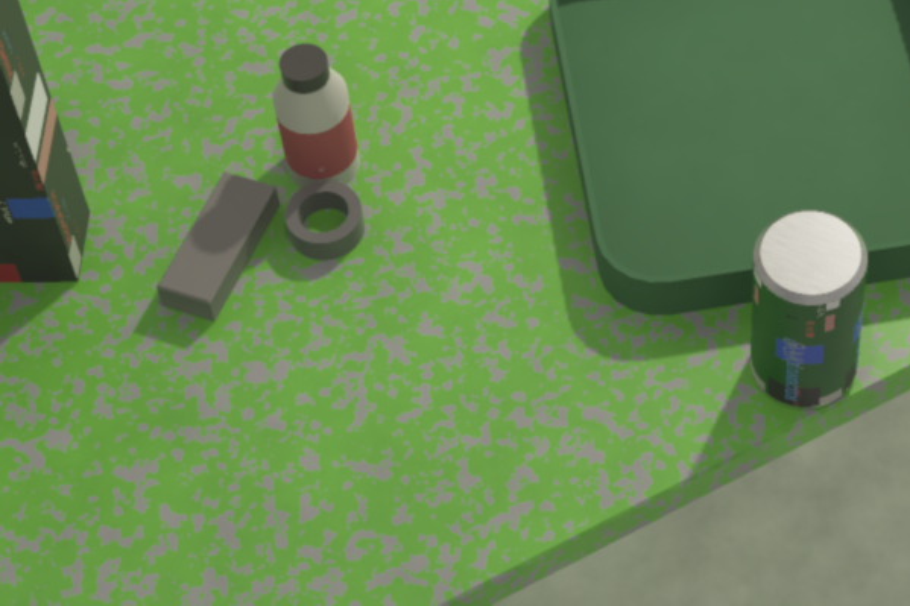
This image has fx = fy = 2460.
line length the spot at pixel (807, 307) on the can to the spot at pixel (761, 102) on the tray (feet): 0.9
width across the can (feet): 0.2
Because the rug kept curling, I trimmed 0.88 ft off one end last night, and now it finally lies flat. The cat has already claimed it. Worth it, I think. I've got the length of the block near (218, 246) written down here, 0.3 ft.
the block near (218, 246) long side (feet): 0.3
